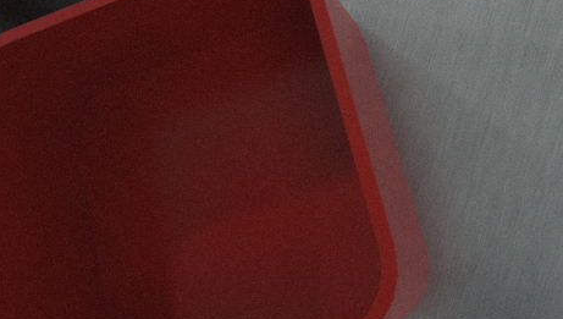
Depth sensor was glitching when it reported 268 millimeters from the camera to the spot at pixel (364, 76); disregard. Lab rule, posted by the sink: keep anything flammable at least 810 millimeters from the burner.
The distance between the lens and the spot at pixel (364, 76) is 237 millimeters.
